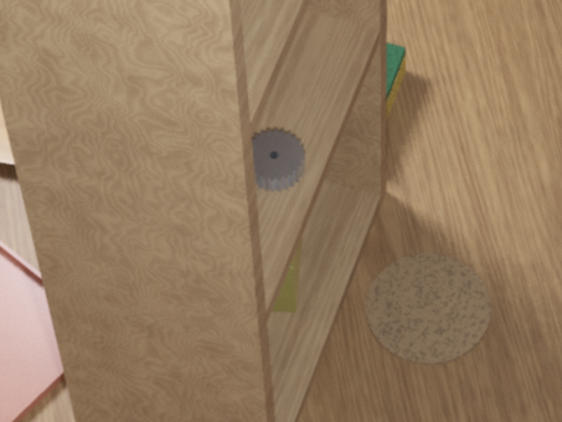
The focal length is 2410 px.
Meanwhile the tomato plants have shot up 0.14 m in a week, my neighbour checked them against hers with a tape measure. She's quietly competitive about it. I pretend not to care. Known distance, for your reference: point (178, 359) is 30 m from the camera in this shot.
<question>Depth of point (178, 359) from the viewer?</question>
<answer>About 1.73 m, going by the photo. Is 30 m a typo?</answer>
